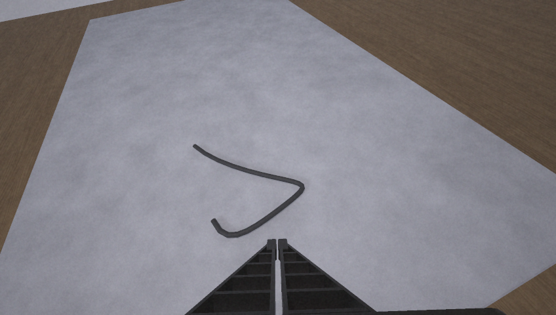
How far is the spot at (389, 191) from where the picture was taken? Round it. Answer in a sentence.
Along the camera's viewing axis, the spot at (389, 191) is 30 cm out.
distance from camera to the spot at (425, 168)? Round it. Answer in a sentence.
Along the camera's viewing axis, the spot at (425, 168) is 32 cm out.
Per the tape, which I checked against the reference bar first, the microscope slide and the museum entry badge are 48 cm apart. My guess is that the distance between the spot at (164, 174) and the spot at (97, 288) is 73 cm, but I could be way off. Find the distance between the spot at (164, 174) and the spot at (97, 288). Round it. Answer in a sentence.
The distance from the spot at (164, 174) to the spot at (97, 288) is 15 cm.
